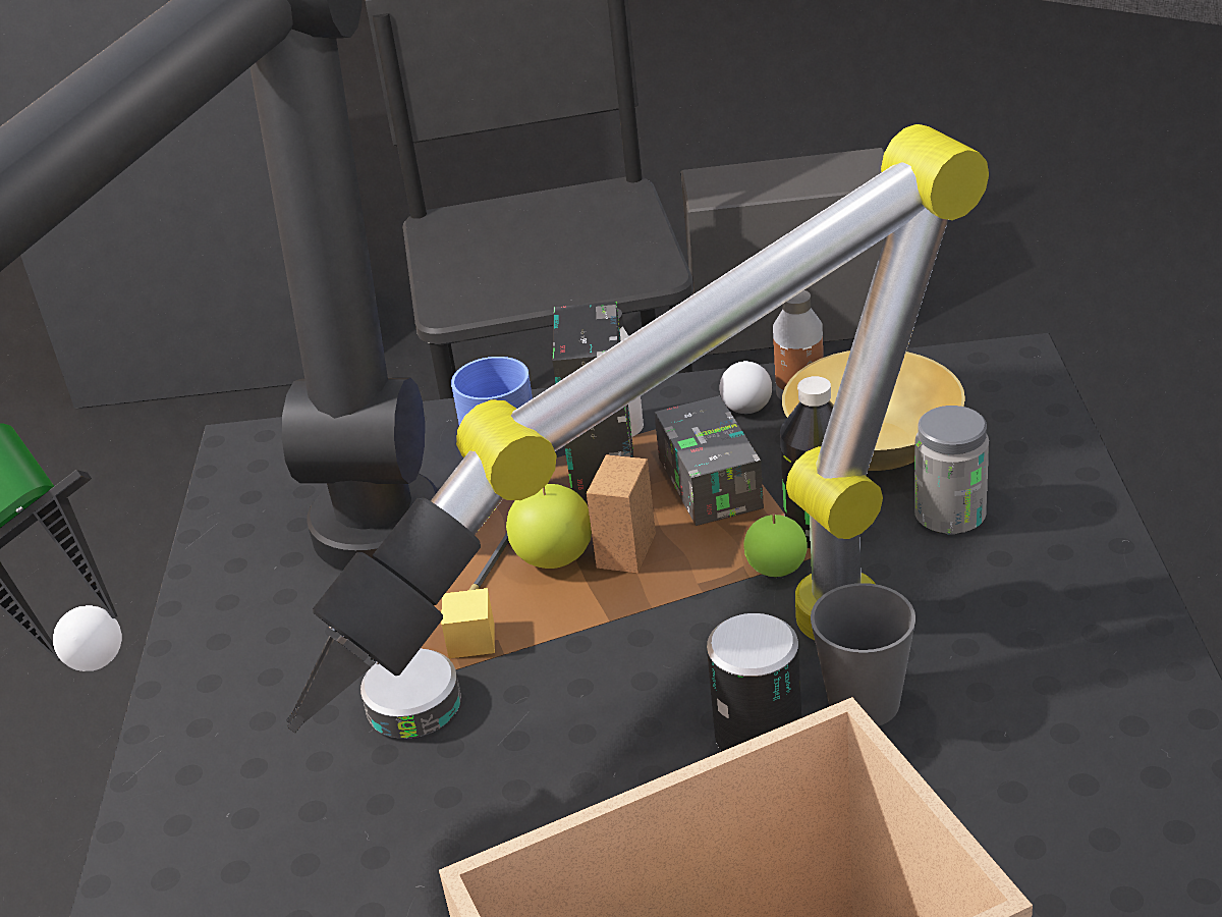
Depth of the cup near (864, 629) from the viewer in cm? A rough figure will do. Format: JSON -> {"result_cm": 141}
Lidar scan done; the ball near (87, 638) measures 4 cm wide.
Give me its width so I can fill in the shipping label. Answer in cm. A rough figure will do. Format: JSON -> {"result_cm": 4}
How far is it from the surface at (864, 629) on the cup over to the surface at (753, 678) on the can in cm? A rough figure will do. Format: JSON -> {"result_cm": 14}
